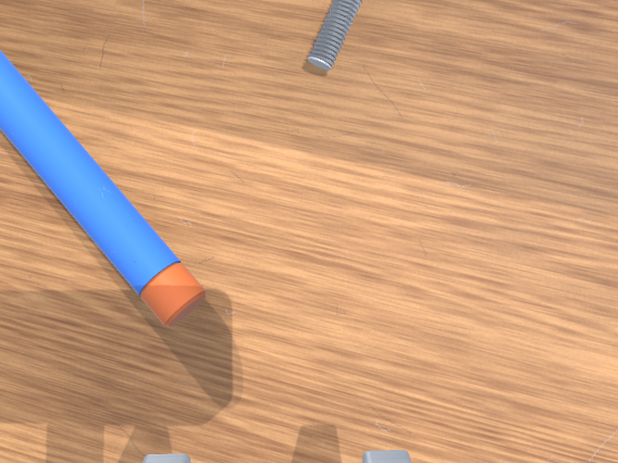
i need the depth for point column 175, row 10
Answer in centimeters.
20.9 centimeters
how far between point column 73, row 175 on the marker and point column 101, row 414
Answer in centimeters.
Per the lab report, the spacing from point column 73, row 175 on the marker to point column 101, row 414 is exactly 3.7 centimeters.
3.7 centimeters
